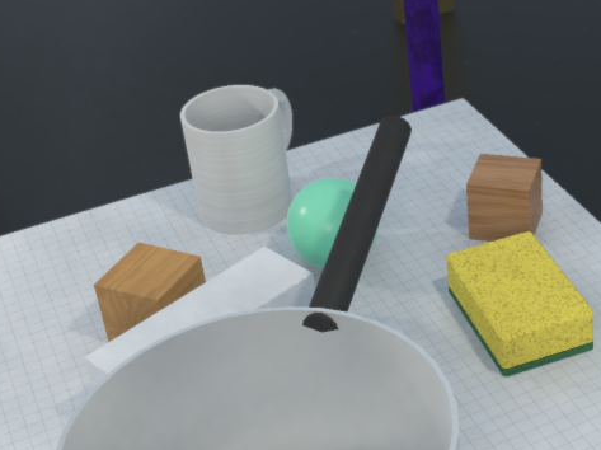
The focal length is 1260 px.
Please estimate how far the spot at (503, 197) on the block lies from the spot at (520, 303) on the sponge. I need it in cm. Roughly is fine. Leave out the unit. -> 11
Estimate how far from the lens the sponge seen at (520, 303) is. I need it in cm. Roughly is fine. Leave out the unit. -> 83
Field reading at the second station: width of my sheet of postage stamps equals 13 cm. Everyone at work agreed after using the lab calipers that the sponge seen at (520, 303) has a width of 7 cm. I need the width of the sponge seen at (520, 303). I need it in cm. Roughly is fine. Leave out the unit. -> 7
